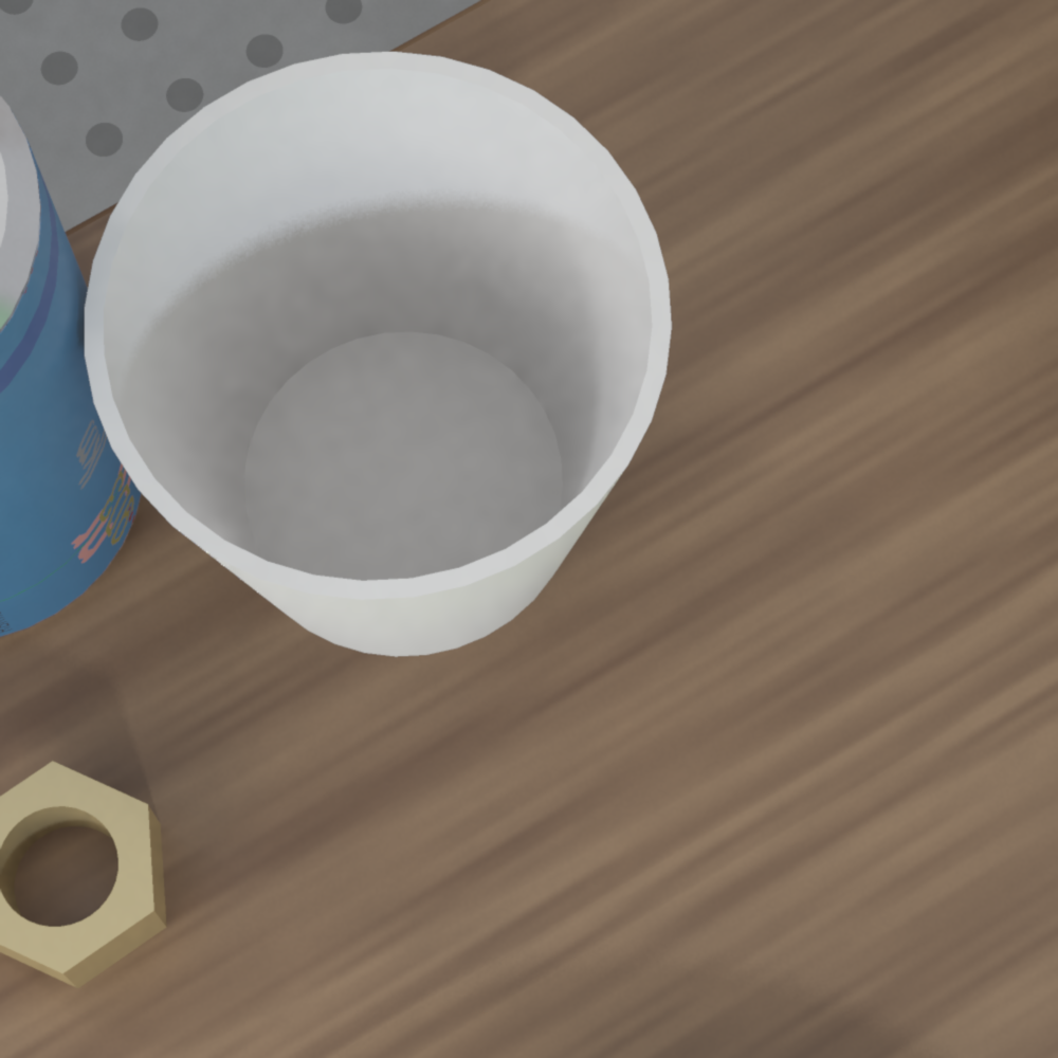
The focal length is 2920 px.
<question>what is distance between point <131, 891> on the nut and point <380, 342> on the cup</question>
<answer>About 11.3 centimetres apart.</answer>
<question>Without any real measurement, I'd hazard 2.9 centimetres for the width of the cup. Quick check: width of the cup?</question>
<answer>Something like 9.2 centimetres.</answer>
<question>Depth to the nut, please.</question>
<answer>Approximately 49.9 centimetres.</answer>
